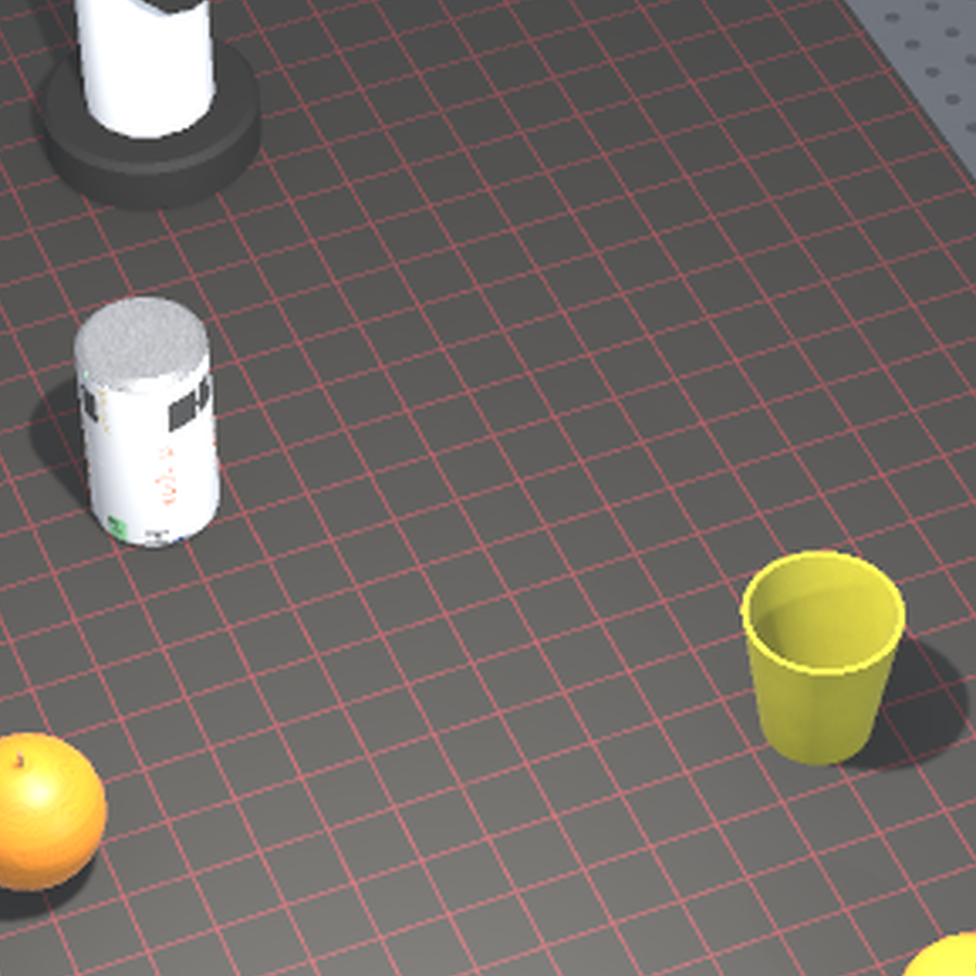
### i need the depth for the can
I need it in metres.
2.16

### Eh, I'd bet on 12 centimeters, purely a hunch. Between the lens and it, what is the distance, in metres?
2.16

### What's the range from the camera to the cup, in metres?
2.14

